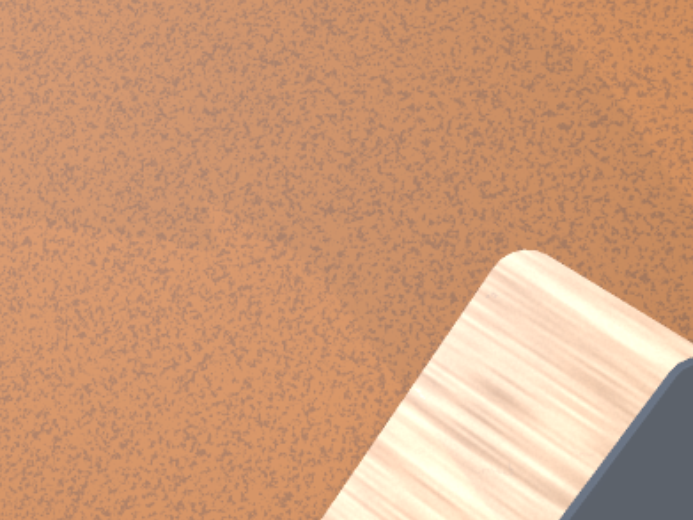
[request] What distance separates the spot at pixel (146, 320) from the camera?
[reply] The distance from the camera to the spot at pixel (146, 320) is 247 mm.
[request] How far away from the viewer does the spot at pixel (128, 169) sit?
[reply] The camera is separated from the spot at pixel (128, 169) by 262 mm.
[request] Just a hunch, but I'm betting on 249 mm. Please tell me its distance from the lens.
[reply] The spot at pixel (128, 169) sits 262 mm from the camera.
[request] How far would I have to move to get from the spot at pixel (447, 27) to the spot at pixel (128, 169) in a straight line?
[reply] Going straight from the spot at pixel (447, 27) to the spot at pixel (128, 169) covers 102 mm.
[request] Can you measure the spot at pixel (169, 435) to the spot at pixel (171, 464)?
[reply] Measured point to point, the spot at pixel (169, 435) and the spot at pixel (171, 464) are 8 mm apart.
